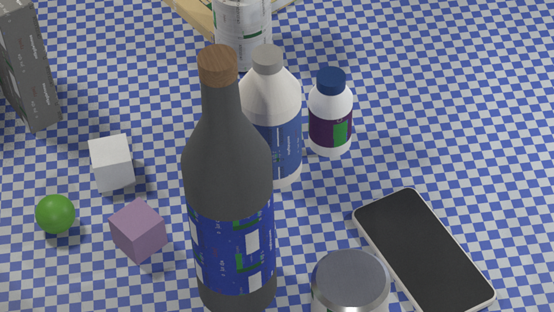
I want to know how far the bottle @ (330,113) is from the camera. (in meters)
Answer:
1.064 m from the camera.
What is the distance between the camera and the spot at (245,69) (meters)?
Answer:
Depth: 1.192 m.
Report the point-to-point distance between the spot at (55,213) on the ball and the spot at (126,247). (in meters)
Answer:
Close to 0.078 m.
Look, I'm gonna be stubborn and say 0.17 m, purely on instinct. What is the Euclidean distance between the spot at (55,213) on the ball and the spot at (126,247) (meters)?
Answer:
About 0.078 m, straight-line.
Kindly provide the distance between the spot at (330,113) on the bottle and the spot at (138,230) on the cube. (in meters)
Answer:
I get 0.227 m.
